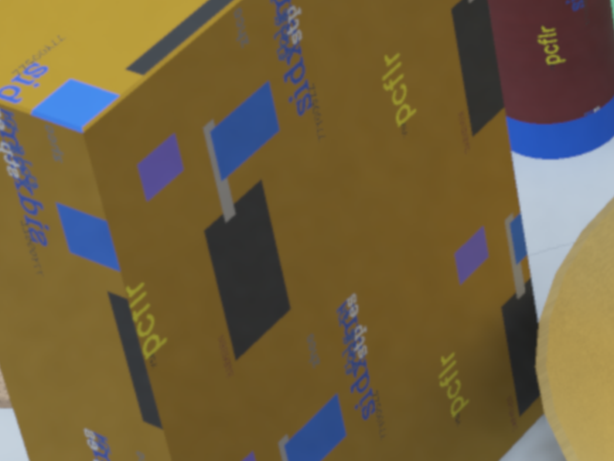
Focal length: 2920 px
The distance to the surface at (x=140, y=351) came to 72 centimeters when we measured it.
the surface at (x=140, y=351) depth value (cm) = 72
